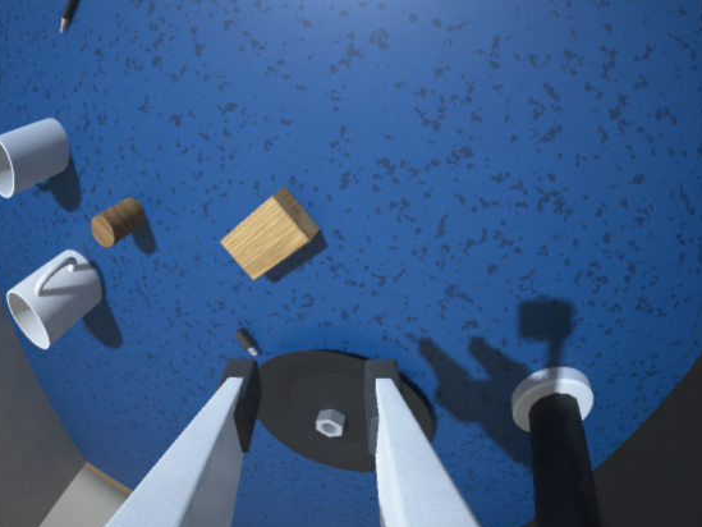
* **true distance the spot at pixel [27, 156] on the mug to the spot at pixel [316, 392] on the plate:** 42.8 centimetres
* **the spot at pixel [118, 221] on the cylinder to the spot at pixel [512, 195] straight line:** 36.2 centimetres
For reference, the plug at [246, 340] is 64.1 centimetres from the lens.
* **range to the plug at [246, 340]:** 64.1 centimetres
